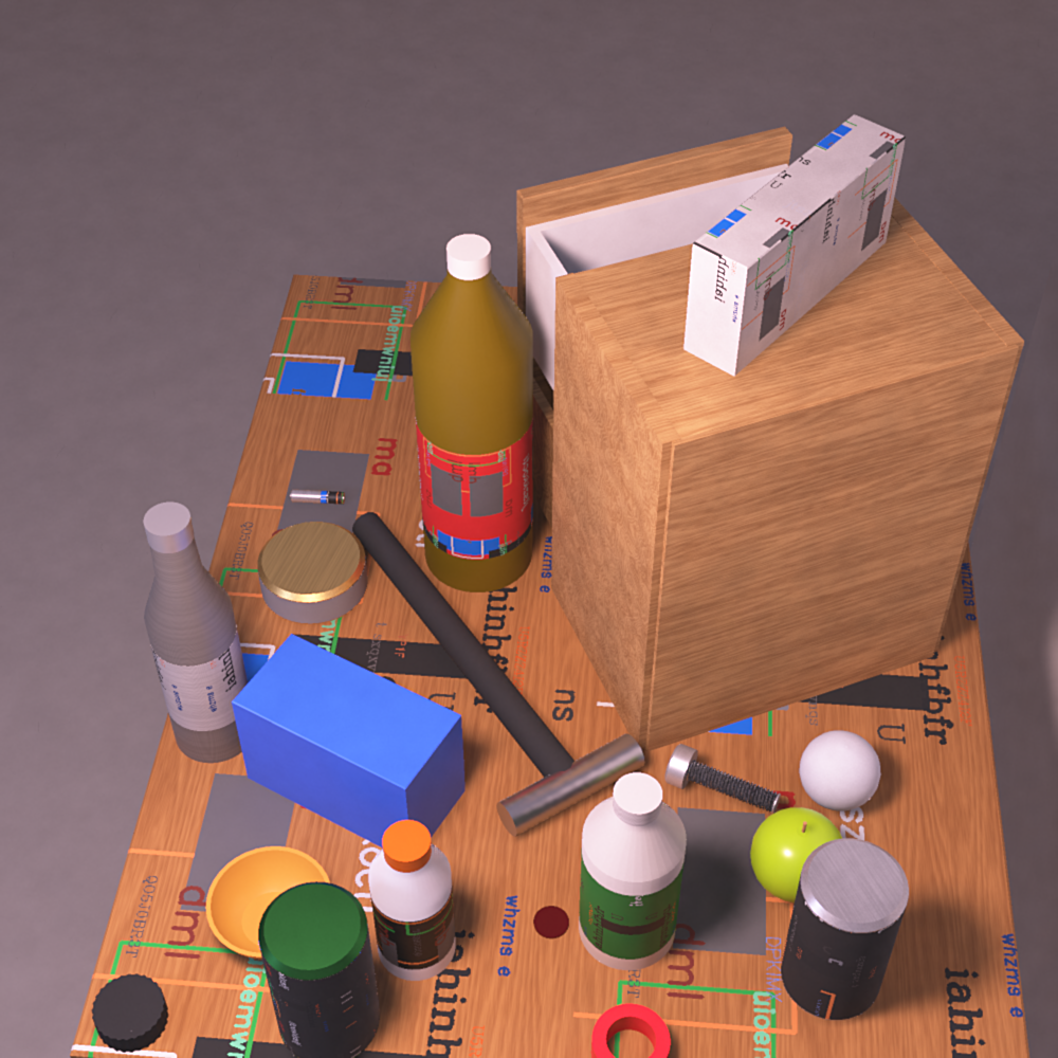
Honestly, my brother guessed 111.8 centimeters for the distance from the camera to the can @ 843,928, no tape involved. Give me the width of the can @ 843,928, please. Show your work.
Distance from the camera ~ 105.3 cm
Edge pixels: (792, 916), (894, 942)
Size in pixels = sqrt((894 - 792)**2 + (942 - 916)**2) = 105 px
Focal length ~ 1700 px
Physical size = distance from the camera * size in pixels / focal length = 105.3 * 105 / 1700 = 6.5 cm
